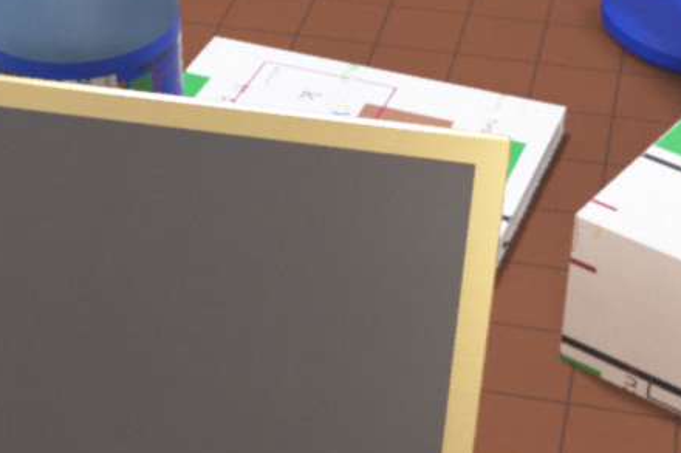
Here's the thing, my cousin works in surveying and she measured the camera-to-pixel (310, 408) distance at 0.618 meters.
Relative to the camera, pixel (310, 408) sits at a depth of 0.618 meters.
